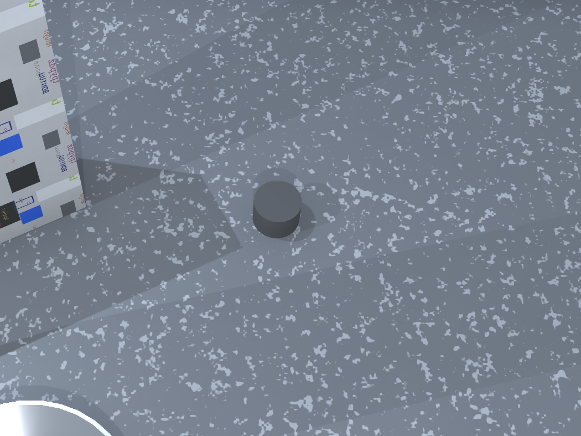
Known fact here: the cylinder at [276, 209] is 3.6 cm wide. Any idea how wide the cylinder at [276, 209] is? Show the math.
Physical size ≈ 3.6 cm, as given
Answer: 3.6 cm
